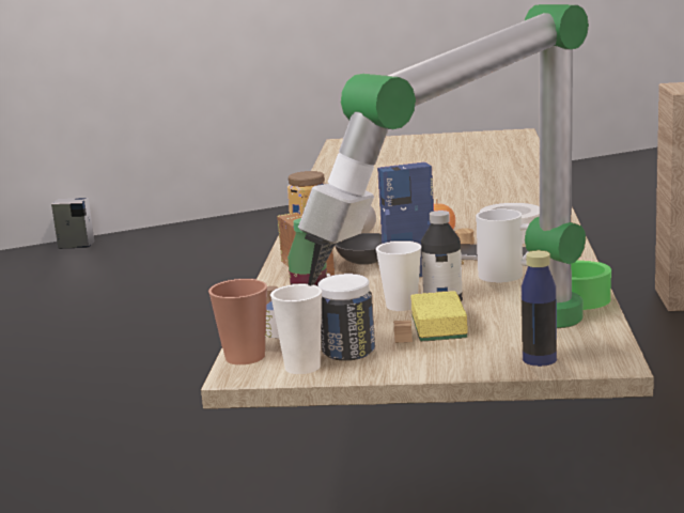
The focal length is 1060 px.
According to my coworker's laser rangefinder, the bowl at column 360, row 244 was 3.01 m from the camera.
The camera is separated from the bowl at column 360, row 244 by 3.01 m.
